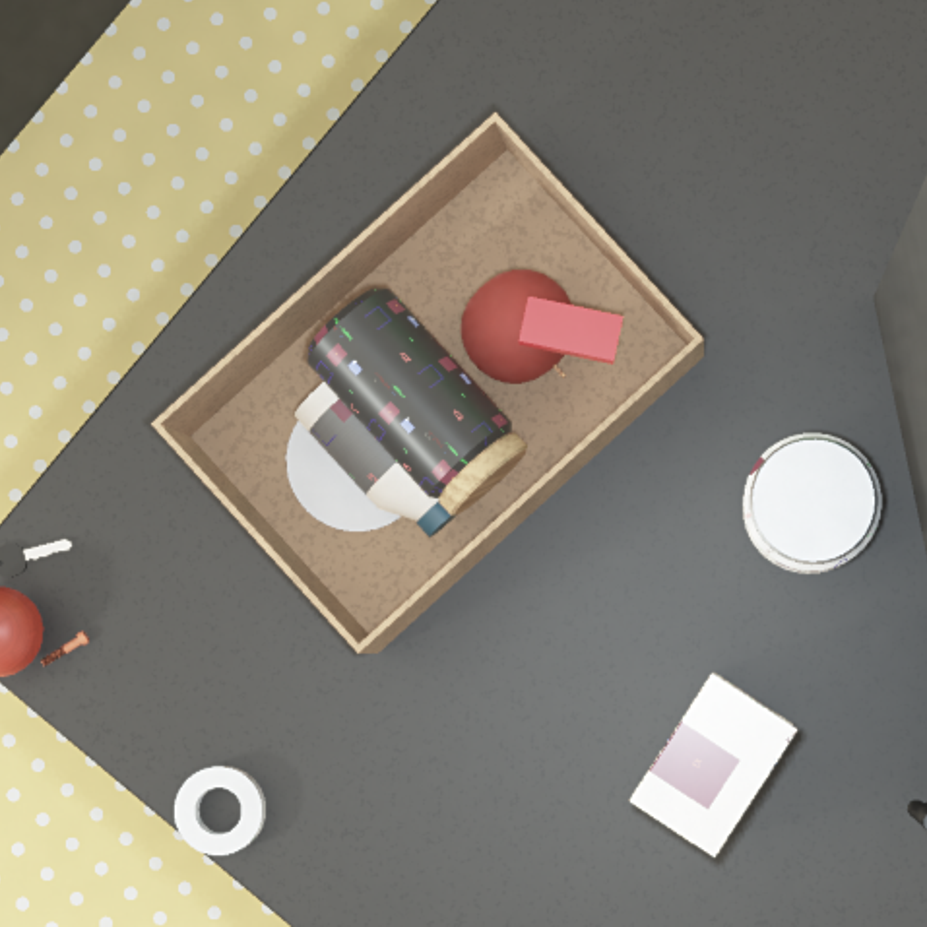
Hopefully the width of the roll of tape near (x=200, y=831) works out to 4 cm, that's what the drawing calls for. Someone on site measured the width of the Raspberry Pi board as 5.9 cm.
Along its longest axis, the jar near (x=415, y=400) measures 15 cm.
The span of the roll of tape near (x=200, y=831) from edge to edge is 6 cm.
